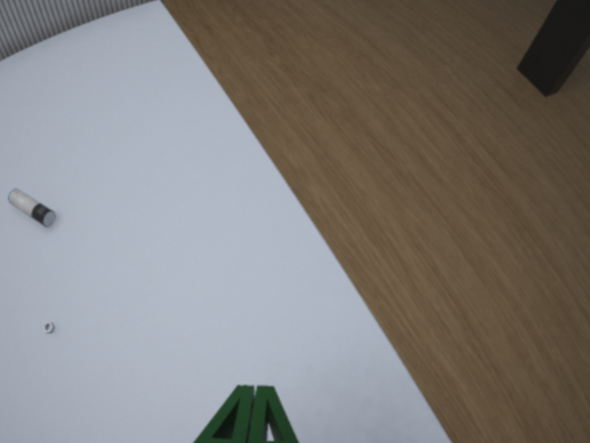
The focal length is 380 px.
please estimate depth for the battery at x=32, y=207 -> 32.3 centimetres
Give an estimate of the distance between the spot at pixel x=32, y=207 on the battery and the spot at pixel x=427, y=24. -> 231.2 centimetres
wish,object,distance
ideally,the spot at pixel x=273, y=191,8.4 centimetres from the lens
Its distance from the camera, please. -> 38.1 centimetres
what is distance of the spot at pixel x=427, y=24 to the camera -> 199.9 centimetres
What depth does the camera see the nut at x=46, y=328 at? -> 28.2 centimetres
